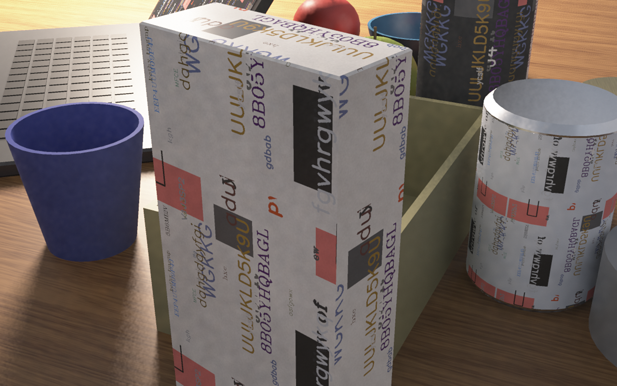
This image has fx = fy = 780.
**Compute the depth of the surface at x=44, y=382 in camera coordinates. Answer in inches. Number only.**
15

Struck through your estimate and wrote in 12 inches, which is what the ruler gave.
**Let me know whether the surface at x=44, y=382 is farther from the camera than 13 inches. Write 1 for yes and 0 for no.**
0

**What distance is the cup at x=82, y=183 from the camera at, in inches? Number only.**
14

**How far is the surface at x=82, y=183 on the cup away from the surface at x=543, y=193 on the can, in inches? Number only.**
8

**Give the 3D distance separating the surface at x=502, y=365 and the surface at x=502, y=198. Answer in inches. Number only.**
3

